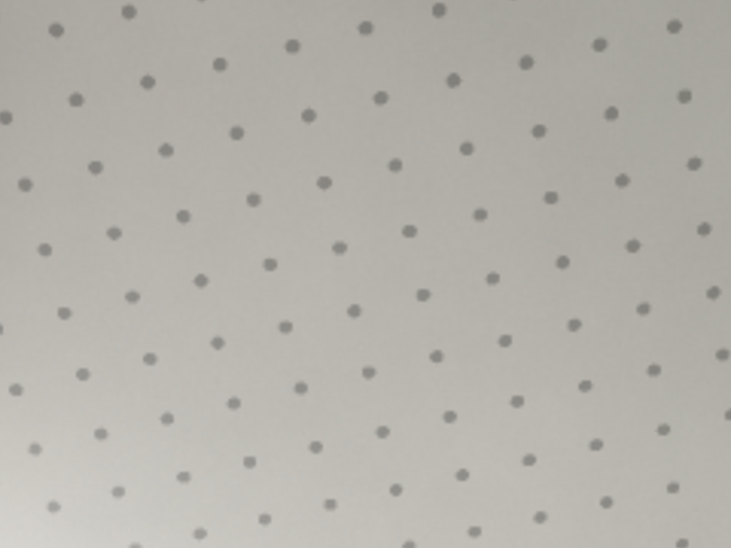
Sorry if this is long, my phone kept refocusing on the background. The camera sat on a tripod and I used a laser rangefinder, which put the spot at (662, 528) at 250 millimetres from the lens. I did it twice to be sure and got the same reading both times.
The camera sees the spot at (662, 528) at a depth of 250 millimetres.
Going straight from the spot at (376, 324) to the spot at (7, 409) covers 51 millimetres.
